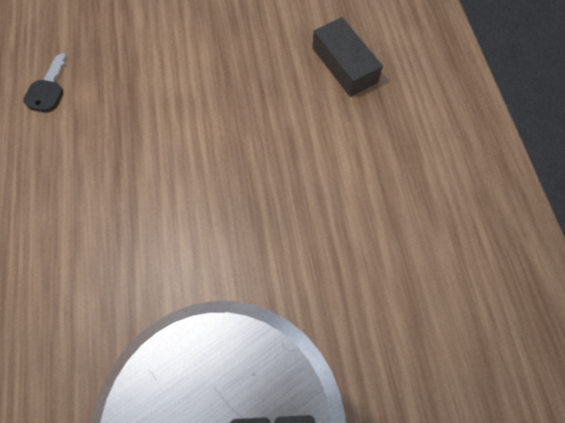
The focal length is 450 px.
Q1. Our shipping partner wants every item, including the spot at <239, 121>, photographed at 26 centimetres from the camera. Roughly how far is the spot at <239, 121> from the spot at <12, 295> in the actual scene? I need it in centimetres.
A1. 16.4 centimetres

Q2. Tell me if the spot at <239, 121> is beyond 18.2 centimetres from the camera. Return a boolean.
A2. true

